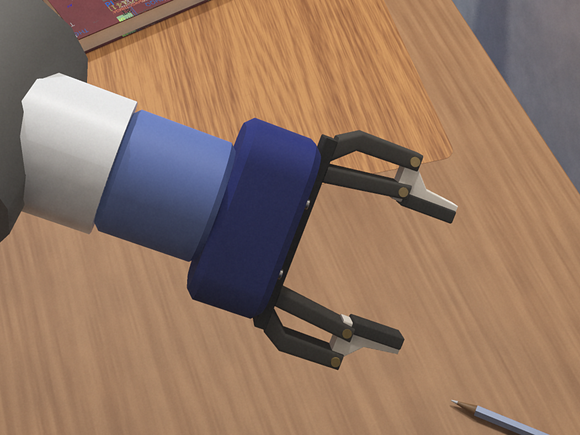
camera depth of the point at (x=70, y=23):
79.2 cm
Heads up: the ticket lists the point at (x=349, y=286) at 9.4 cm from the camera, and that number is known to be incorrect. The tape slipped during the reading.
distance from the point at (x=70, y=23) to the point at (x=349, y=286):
32.4 cm
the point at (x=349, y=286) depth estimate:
65.6 cm
